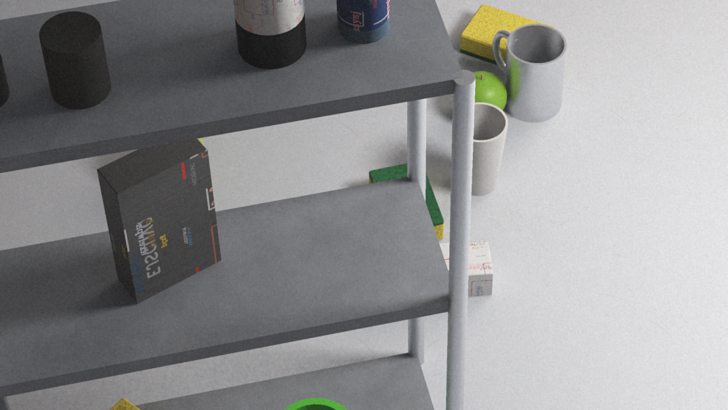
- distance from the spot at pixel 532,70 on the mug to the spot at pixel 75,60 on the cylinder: 3 ft
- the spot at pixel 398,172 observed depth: 7 ft
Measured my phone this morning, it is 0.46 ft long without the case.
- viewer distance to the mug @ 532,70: 8 ft
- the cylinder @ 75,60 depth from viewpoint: 5 ft
